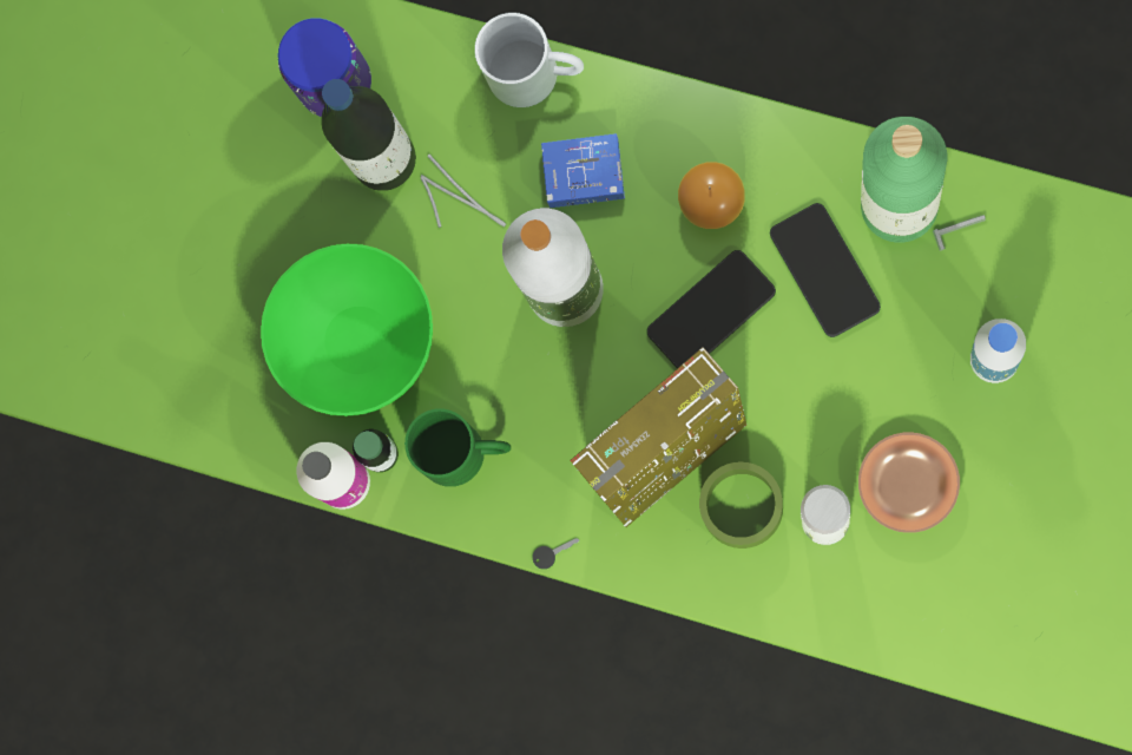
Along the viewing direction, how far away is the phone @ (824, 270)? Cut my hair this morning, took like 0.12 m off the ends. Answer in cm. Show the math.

Actual size ≈ 6.8 cm
Edges: (798, 285), (851, 255)
Apparent size = √((851 - 798)² + (285 - 255)²) = 61 px
Focal length ≈ 2660 px
Depth = focal length × actual size / apparent size = 2660 × 6.8 / 61 = 296.5 cm
